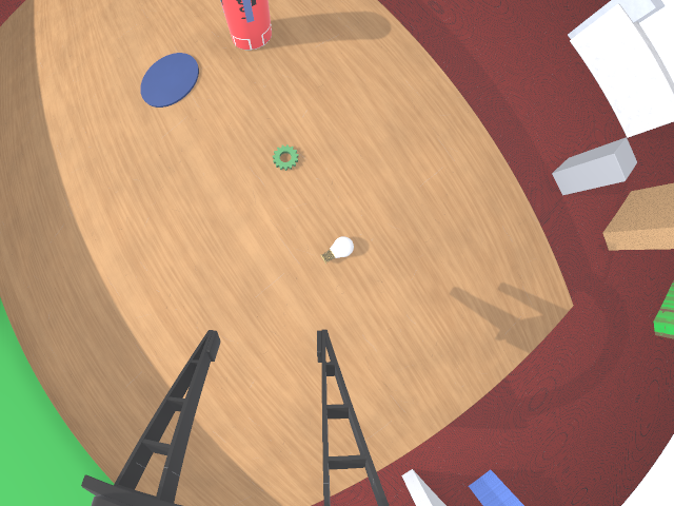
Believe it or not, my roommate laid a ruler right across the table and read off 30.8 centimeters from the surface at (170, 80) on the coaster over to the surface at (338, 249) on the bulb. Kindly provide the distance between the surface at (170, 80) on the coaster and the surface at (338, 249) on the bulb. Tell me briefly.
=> It comes to 30.8 centimeters.
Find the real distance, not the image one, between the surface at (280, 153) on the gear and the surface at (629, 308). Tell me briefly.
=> I get 235.2 centimeters.
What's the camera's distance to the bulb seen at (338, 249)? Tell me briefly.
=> 31.3 centimeters from the camera.
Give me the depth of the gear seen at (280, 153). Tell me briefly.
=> 31.9 centimeters.
